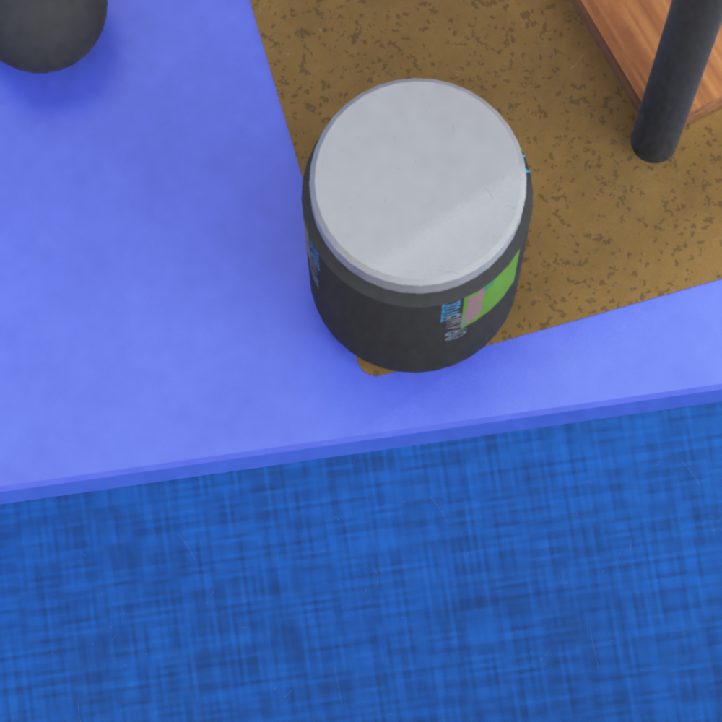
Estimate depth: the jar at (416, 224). about 92.5 centimeters
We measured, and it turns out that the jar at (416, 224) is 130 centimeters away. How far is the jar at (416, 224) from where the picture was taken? 130 centimeters
